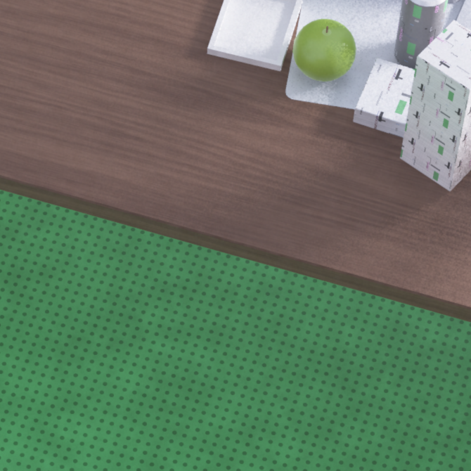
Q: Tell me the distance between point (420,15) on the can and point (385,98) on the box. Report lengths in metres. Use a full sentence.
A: Measured in 3D, the distance from point (420,15) on the can to point (385,98) on the box is 0.11 metres.
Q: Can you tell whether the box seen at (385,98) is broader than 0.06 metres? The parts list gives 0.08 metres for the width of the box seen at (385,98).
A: yes
